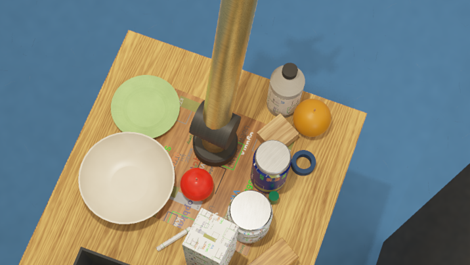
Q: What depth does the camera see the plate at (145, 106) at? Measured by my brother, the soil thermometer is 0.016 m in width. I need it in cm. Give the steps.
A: Real span ≈ 14.6 cm
Edges: (112, 98), (179, 112)
Span in the image = sqrt((179 - 112)^2 + (112 - 98)^2) = 68 px
Focal length ≈ 700 px
Depth = focal length * real span / span in the image = 700 * 14.6 / 68 = 150.3 cm
